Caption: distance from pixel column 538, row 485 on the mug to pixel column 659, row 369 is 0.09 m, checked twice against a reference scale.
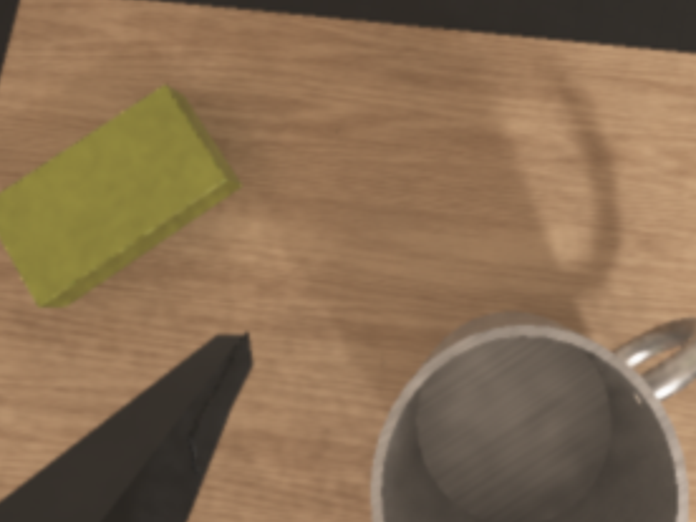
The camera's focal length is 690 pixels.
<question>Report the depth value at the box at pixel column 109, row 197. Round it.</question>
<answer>~0.27 m</answer>
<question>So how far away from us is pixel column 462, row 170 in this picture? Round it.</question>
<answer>~0.26 m</answer>
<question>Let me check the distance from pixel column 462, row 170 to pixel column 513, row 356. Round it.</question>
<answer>~0.07 m</answer>
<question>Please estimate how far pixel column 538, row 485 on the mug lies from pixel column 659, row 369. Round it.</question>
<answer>0.09 m</answer>
